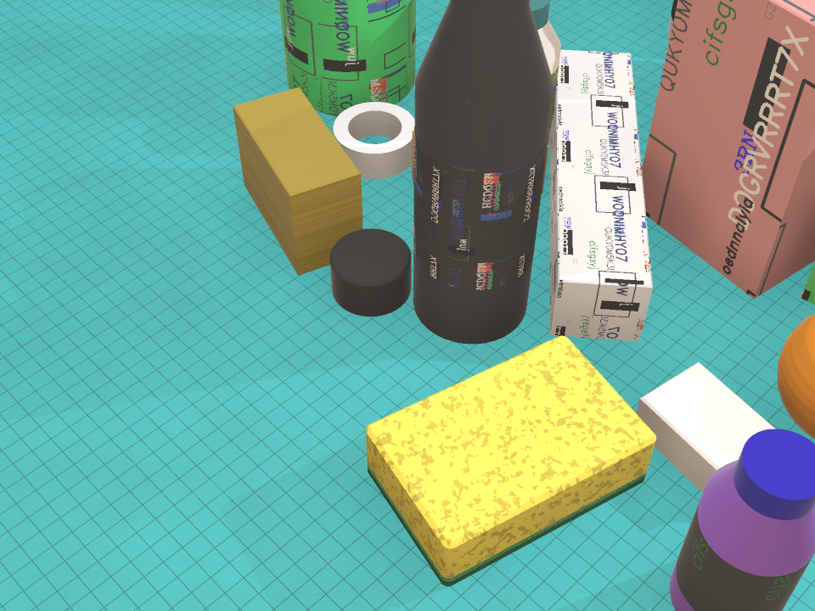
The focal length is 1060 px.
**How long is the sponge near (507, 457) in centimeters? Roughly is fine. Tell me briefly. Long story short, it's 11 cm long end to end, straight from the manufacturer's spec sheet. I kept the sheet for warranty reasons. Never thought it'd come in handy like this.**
Along its longest axis, the sponge near (507, 457) measures 11 cm.

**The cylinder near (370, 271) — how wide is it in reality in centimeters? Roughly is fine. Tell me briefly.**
For the cylinder near (370, 271), the width is 4 cm.

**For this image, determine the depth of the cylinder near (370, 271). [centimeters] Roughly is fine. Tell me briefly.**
Seen from the camera, the cylinder near (370, 271) lies at a depth of 53 cm.

